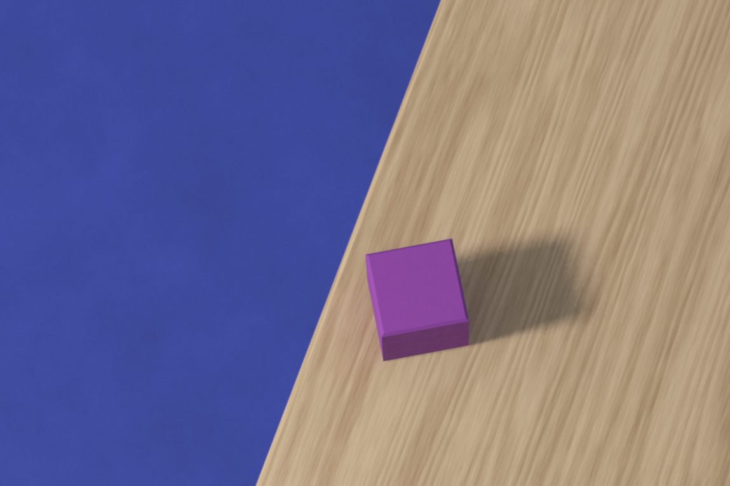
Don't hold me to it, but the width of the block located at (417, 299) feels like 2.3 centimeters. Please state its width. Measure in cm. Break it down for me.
Distance ≈ 117.0 cm
Endpoints: (373, 308), (463, 291)
Size in the image = √((463 − 373)² + (308 − 291)²) = 92 px
Focal length ≈ 3430 px
True size = distance × size in the image ÷ focal length = 117.0 × 92 ÷ 3430 = 3.1 cm
